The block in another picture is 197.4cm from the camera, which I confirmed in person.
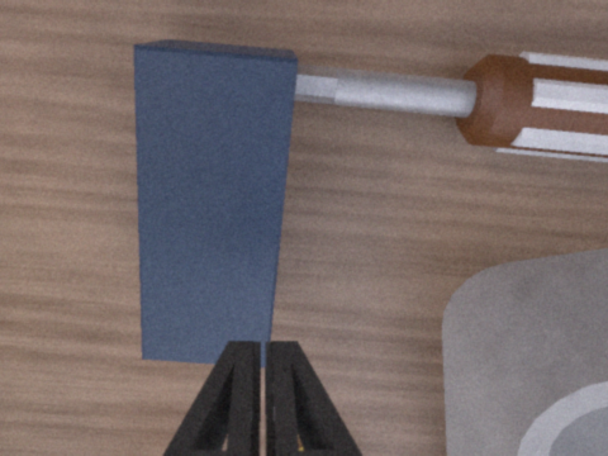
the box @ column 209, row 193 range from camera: 10.3cm
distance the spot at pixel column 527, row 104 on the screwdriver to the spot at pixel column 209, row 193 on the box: 7.3cm
